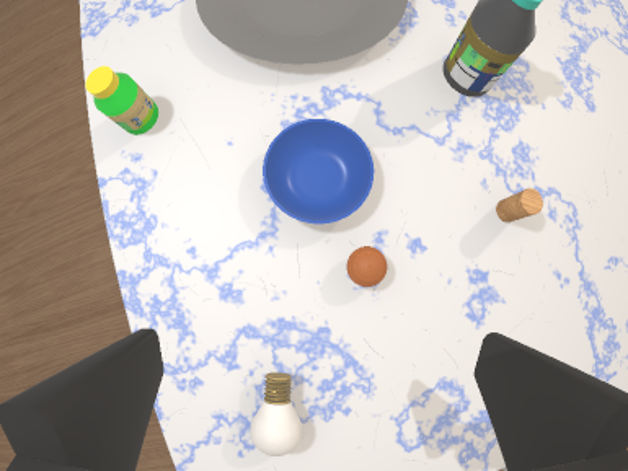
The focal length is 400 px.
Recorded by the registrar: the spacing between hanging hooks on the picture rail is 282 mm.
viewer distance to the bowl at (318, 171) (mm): 400
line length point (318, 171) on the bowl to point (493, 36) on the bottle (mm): 217
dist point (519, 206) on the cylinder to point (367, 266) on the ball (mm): 160
